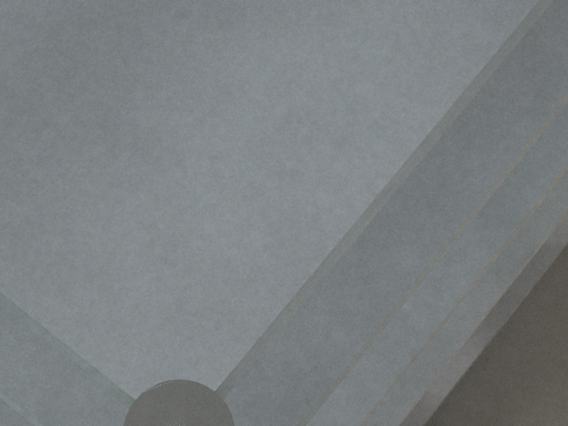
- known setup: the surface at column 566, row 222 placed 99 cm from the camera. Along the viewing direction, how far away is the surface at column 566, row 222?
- 99 cm
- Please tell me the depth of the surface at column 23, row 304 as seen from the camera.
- approx. 36 cm
